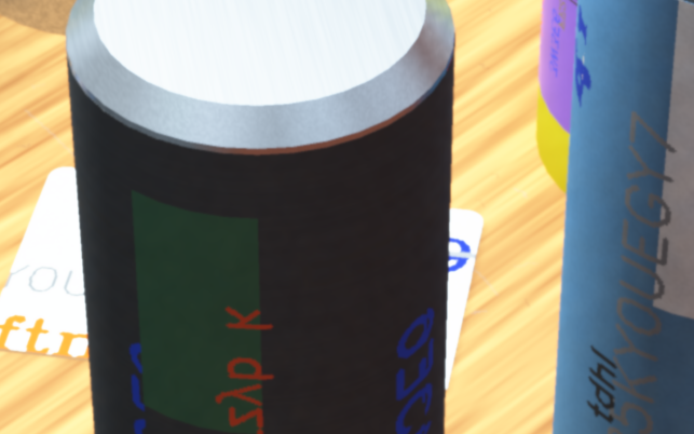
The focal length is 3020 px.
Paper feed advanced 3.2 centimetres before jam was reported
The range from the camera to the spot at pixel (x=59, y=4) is 62.8 centimetres.
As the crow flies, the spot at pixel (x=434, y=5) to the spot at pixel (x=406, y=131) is 2.1 centimetres.
